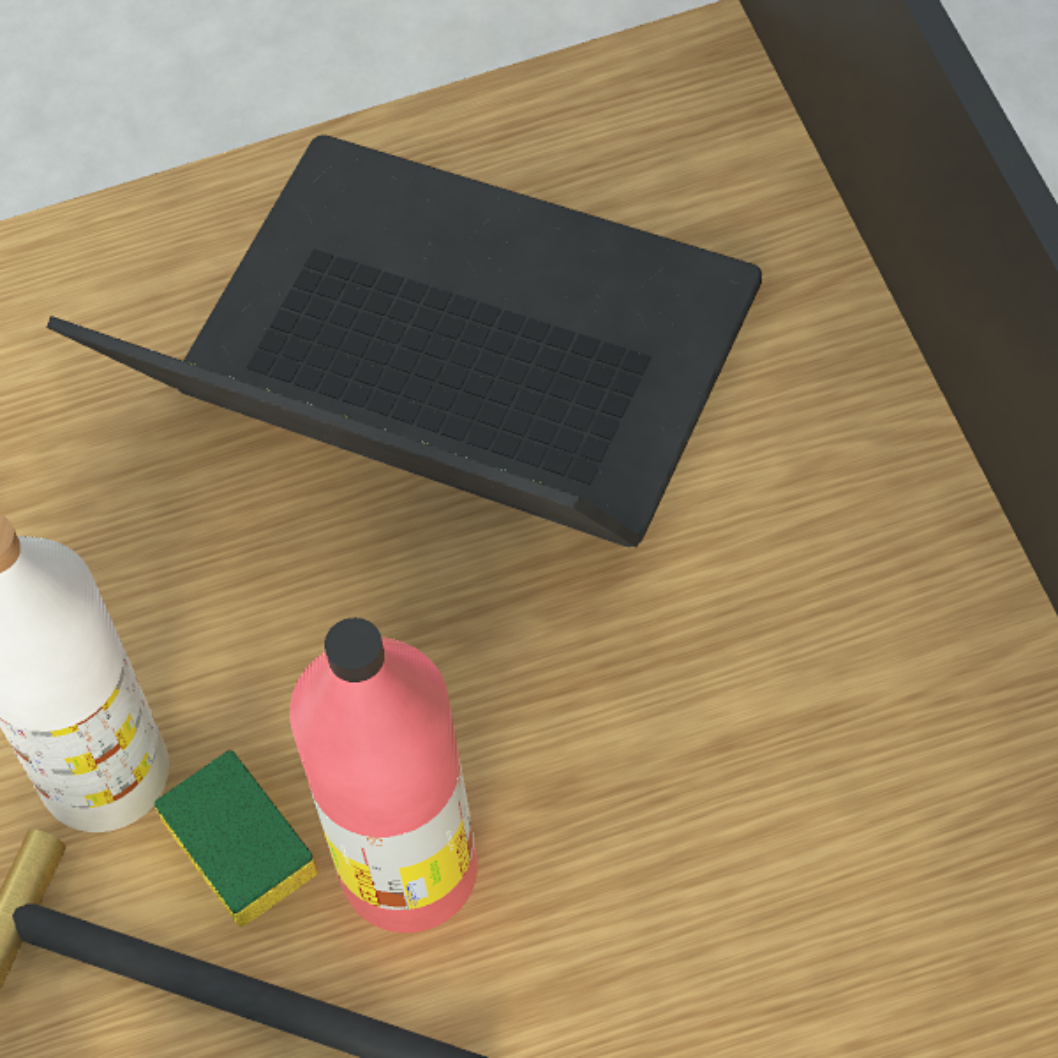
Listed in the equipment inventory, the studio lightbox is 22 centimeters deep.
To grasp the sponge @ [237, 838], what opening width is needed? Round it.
Approx. 6 centimeters.
